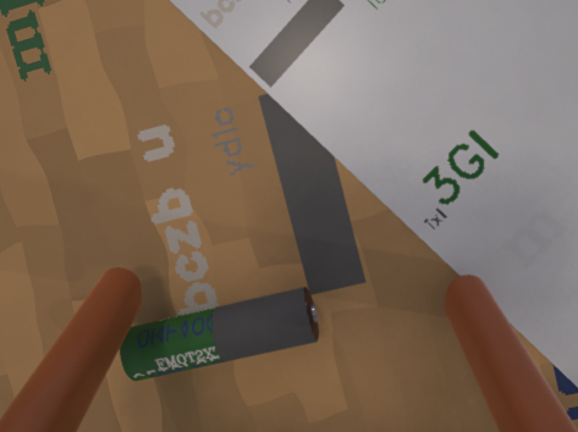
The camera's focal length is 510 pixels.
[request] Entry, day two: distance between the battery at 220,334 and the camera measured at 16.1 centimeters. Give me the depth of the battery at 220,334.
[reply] 16.1 centimeters from the camera.
